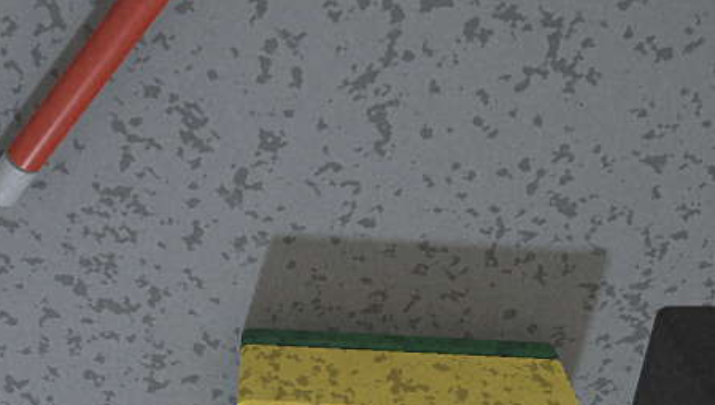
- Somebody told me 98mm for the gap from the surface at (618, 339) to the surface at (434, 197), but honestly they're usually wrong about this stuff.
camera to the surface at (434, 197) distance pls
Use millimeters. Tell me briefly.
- It's roughly 214 millimeters from the lens.
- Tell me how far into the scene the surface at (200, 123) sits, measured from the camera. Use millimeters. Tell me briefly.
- I'd estimate 198 millimeters.
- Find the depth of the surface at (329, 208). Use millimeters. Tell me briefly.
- Close to 213 millimeters.
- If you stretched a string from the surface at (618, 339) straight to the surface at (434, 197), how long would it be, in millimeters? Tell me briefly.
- My estimate is 72 millimeters.
